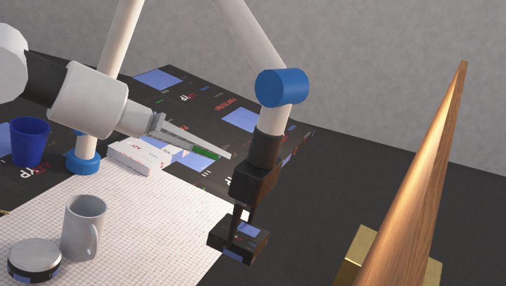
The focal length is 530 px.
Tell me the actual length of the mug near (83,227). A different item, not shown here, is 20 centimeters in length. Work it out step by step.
Depth ≈ 97.2 cm
Edges: (75, 261), (89, 194)
Size in pixels = √((89 − 75)² + (261 − 194)²) = 68 px
True size = depth × size in pixels ÷ focal length = 97.2 × 68 ÷ 530 = 12.5 cm
